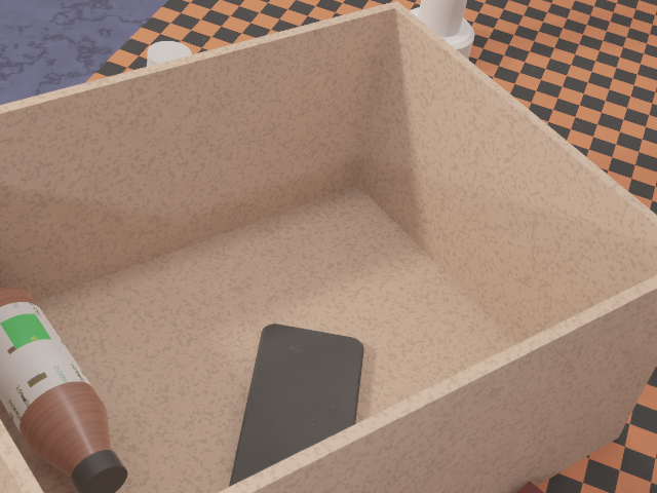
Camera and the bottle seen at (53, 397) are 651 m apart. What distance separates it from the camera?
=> I think there's been a mix-up: it looks like 651 millimeters, not 651 m.
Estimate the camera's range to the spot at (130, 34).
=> 2454 millimeters
